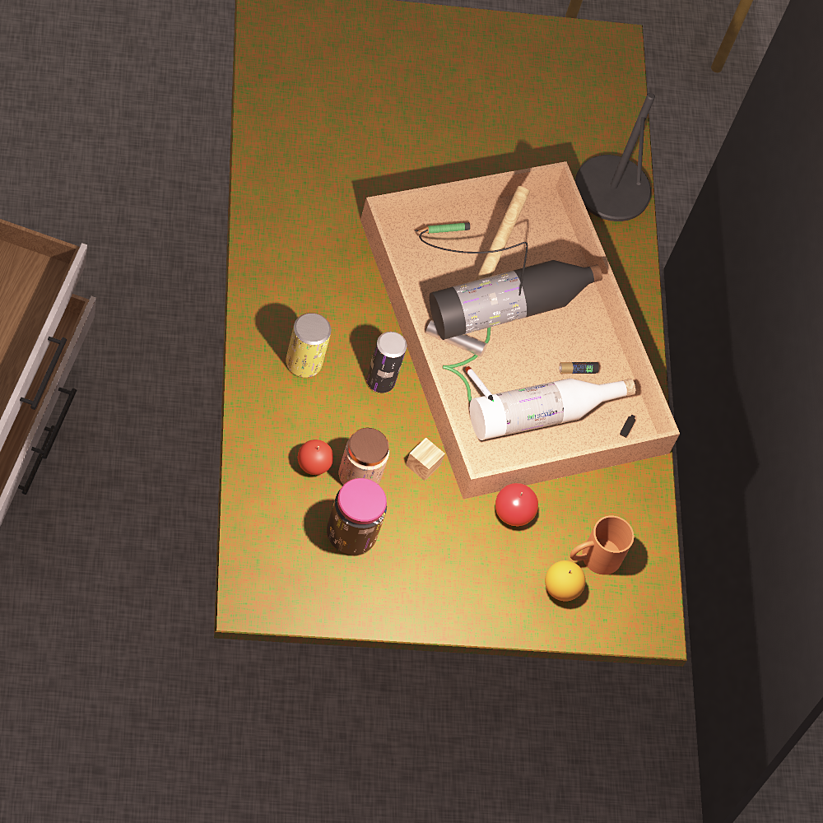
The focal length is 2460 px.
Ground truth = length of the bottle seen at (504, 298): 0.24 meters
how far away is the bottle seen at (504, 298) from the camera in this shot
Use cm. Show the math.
Real span ~ 24.0 cm (as stated)
Edge pixels: (432, 317), (600, 271)
Span in the image = sqrt((600 - 432)**2 + (317 - 271)**2) = 174 px
Distance from the camera = focal length * real span / span in the image = 2460 * 24.0 / 174 = 339.3 cm
